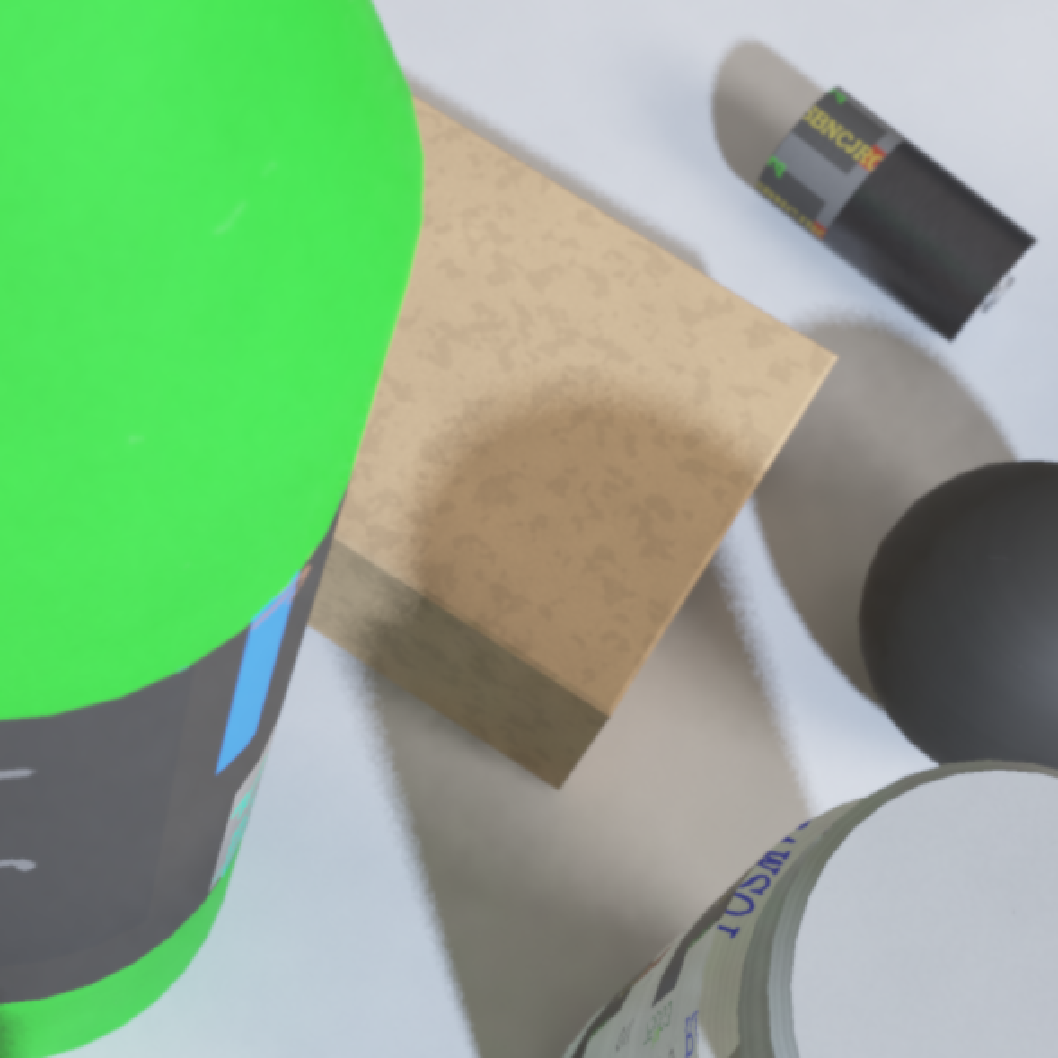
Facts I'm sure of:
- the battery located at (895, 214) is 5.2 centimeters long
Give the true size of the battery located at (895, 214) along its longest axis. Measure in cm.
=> 5.2 centimeters
